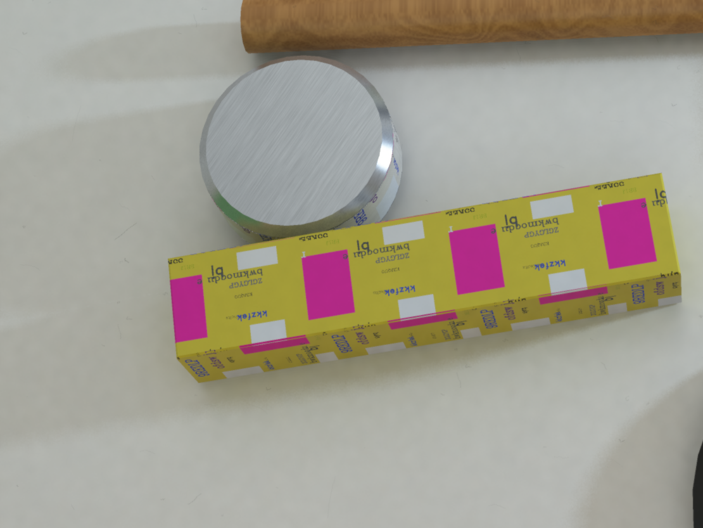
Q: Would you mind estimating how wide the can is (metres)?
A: 0.085
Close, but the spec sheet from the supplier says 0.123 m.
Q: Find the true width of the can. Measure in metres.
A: 0.123
